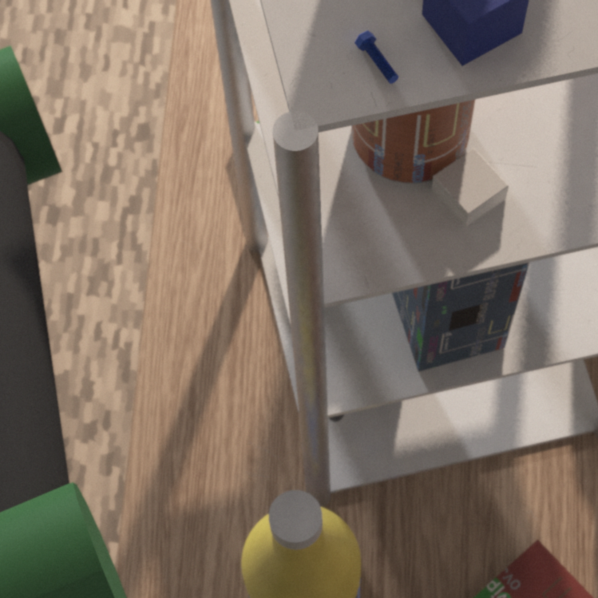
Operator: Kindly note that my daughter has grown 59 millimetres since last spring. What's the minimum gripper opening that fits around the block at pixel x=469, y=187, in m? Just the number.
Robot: 0.031
